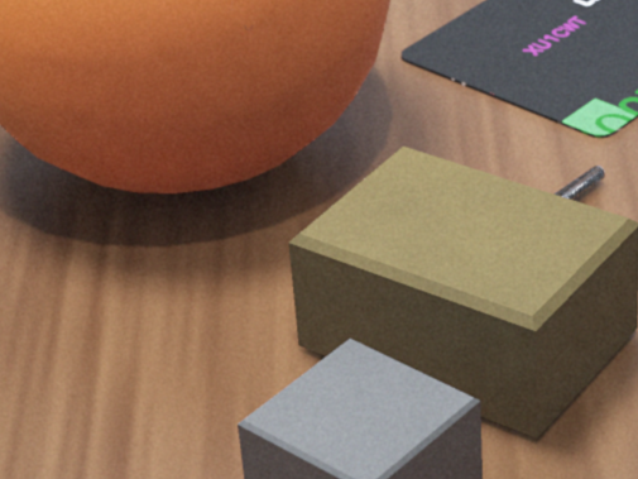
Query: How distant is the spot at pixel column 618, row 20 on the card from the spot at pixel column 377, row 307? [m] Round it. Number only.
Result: 0.13
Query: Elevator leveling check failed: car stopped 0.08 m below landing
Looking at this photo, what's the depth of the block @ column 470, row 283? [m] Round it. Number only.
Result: 0.31
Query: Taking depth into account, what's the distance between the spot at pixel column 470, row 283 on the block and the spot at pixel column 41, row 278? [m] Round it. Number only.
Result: 0.09
